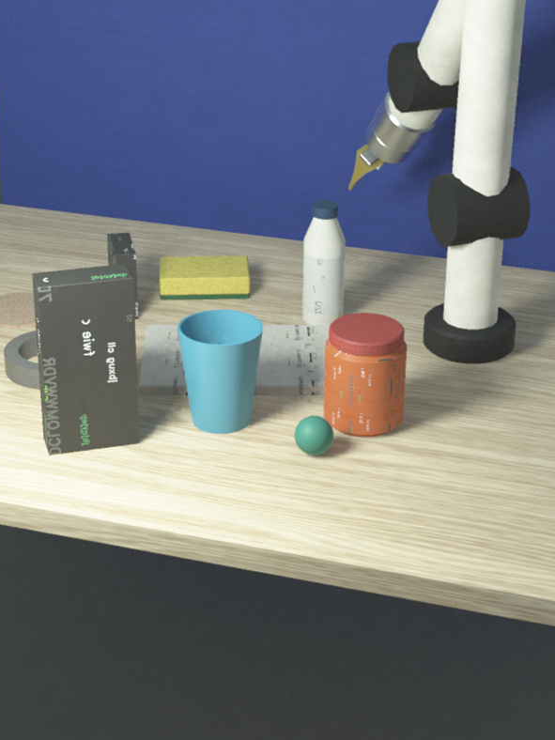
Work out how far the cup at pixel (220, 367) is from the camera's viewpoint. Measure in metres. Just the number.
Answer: 1.57
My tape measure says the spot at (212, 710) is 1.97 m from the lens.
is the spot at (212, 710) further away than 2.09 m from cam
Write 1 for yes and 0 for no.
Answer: 0
